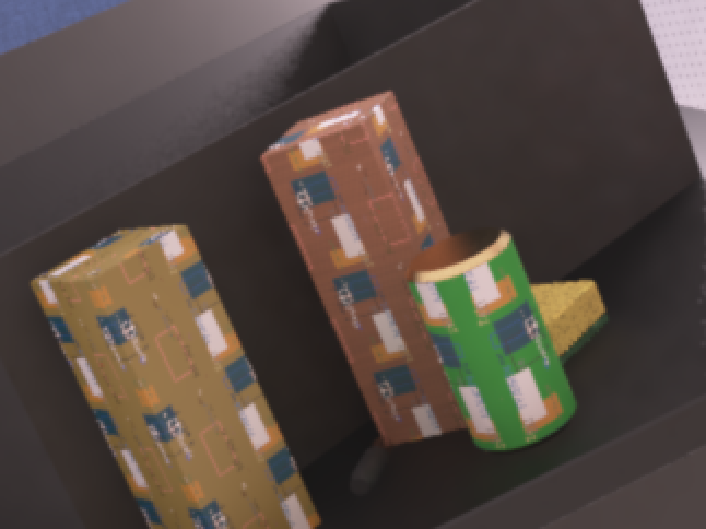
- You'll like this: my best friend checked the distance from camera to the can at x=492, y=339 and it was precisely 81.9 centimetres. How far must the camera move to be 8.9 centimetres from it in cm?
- That comes to 73 centimetres.
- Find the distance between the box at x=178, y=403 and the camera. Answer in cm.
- It's 80.4 centimetres away.
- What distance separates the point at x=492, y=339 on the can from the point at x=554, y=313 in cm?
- It comes to 12.9 centimetres.
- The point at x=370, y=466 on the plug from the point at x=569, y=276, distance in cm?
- 28.3 centimetres
